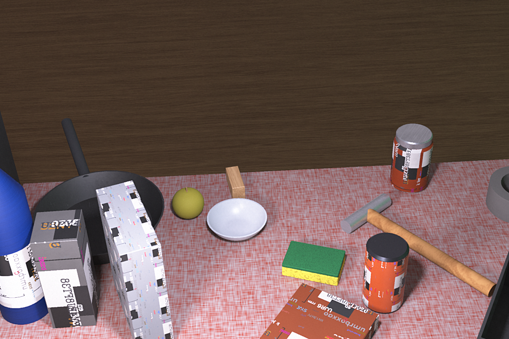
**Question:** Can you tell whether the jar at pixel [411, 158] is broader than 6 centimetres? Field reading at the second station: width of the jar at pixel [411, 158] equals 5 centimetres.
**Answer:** no

